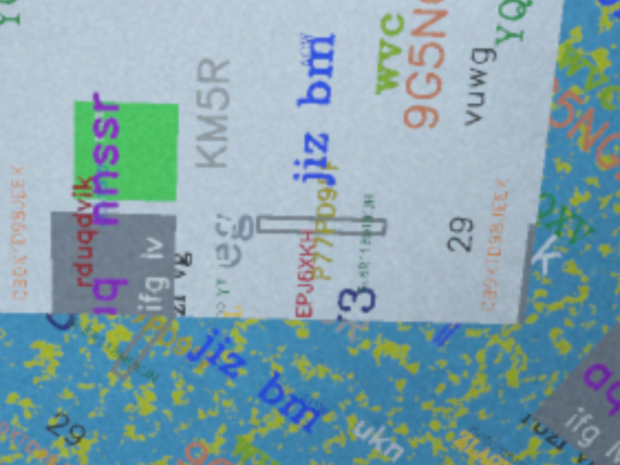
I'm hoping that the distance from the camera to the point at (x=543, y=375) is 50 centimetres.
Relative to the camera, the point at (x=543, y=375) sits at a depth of 41.3 centimetres.
